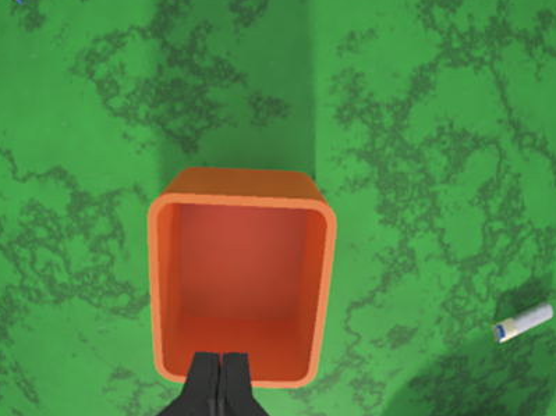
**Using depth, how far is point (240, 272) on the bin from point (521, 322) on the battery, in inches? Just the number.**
8.4

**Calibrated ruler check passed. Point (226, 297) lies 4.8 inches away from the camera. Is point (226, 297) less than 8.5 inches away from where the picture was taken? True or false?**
True.

